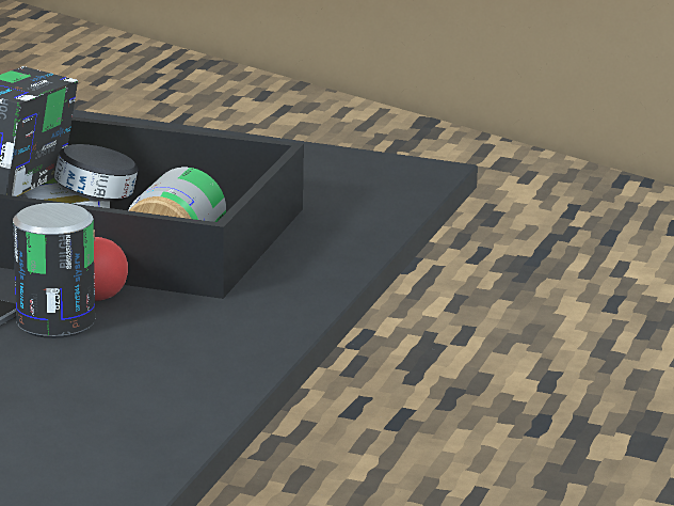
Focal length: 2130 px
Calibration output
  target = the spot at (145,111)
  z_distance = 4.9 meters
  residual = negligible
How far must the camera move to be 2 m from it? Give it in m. 2.9 m
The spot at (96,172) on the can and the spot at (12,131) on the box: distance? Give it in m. 0.12 m
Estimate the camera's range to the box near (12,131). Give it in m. 2.15 m
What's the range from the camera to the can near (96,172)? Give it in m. 2.23 m
